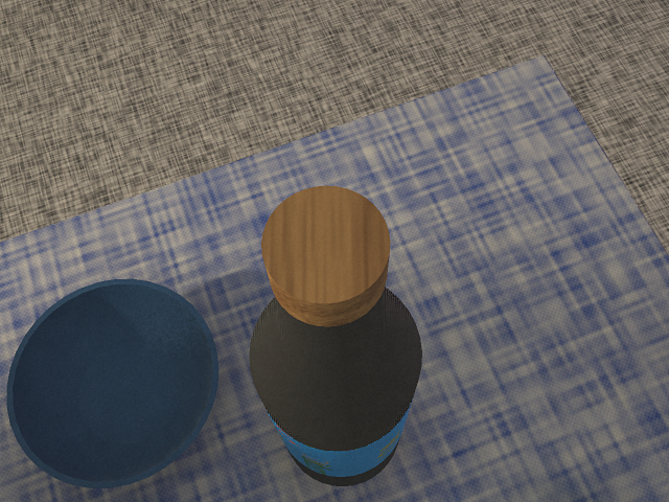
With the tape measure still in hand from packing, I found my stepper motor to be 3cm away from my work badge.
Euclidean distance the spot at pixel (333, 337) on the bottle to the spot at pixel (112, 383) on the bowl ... 24cm
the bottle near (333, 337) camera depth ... 19cm
